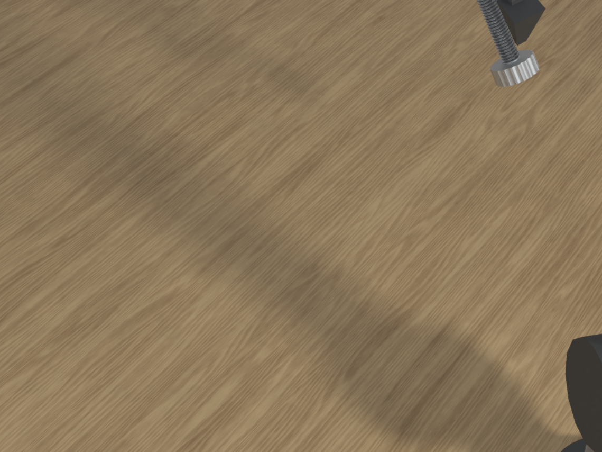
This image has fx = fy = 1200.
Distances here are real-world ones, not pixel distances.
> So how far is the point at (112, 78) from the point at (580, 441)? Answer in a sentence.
The vector from the point at (112, 78) to the point at (580, 441) has a length of 83.9 centimeters.
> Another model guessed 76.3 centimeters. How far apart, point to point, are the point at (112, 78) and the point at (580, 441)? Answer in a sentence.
Measured in 3D, the distance from the point at (112, 78) to the point at (580, 441) is 83.9 centimeters.
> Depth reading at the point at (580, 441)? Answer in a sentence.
The camera depth at the point at (580, 441) is 110.8 centimeters.
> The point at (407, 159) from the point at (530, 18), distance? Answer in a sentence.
The straight-line distance between the point at (407, 159) and the point at (530, 18) is 40.1 centimeters.
